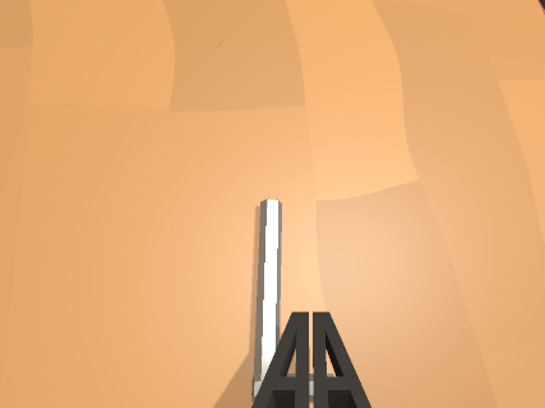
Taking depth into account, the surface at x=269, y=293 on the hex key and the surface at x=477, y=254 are 3.4 in apart.
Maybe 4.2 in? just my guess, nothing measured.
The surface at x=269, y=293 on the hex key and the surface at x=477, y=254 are 3.4 in apart.
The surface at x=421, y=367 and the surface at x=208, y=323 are 2.9 in apart.
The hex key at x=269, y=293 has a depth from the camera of 5 in.
